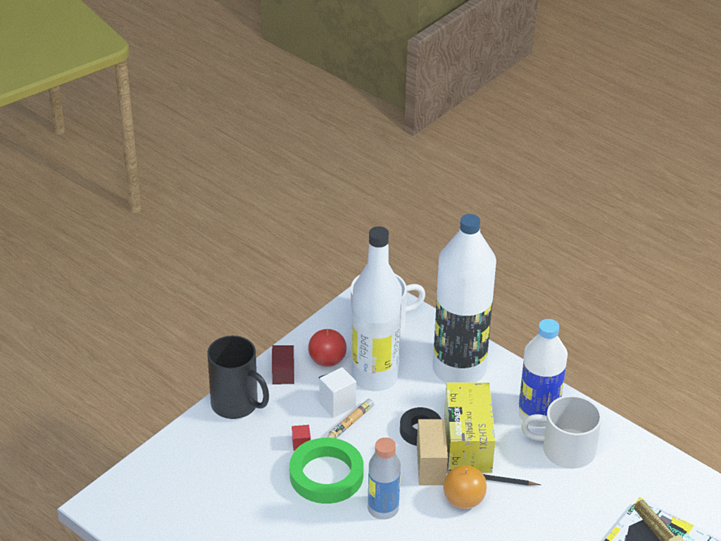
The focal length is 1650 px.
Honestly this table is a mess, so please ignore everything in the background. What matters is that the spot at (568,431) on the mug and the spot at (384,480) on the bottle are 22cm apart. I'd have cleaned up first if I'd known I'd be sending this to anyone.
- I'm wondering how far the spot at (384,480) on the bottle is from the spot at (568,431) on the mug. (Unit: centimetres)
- 22 centimetres
